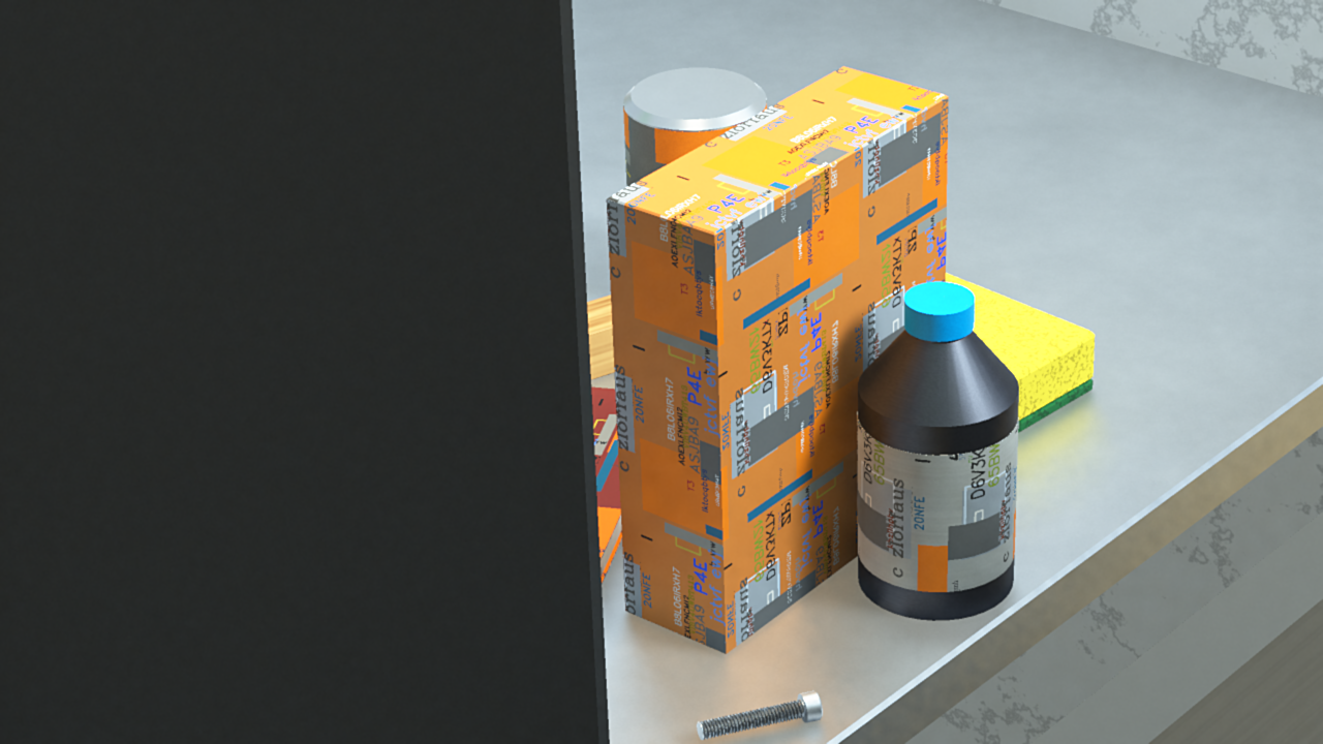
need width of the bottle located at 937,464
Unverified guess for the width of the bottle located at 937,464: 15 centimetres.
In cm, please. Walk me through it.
Distance ≈ 130.0 cm
Edges: (858, 451), (1017, 451)
Apparent size = 1017 − 858 = 159 px
Focal length ≈ 3020 px
Real size = distance × apparent size ÷ focal length = 130.0 × 159 ÷ 3020 = 6.8 cm
